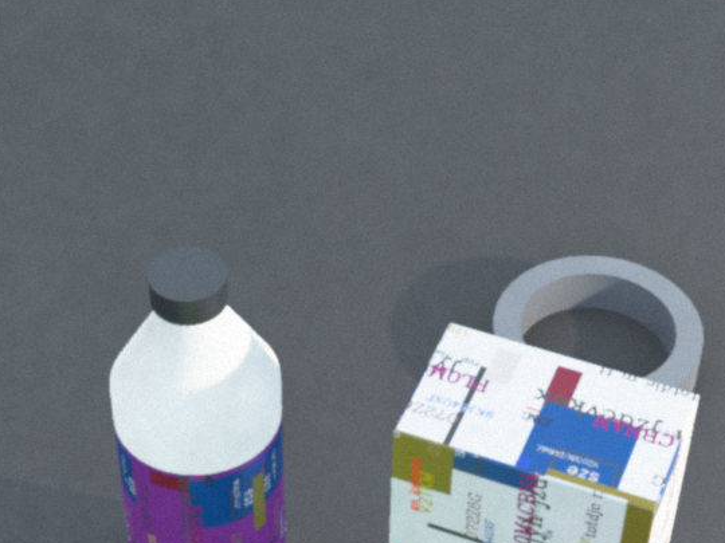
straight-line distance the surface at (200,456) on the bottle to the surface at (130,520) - 7 centimetres
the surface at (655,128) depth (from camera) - 109 centimetres
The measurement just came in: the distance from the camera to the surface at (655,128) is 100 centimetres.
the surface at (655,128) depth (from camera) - 100 centimetres
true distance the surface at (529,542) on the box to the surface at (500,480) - 3 centimetres
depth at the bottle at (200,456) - 69 centimetres
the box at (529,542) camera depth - 65 centimetres
